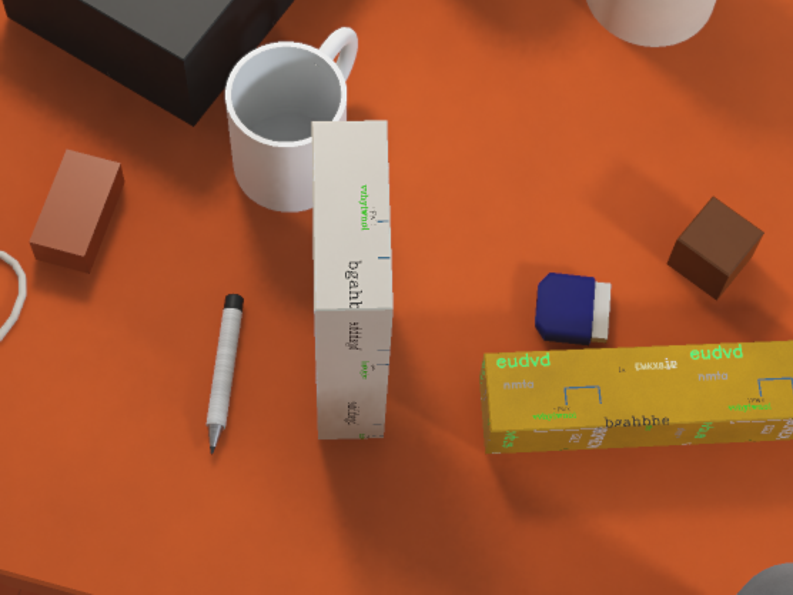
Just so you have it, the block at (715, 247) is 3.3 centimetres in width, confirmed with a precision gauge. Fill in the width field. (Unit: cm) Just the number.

3.3

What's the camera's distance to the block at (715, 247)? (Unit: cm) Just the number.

84.7

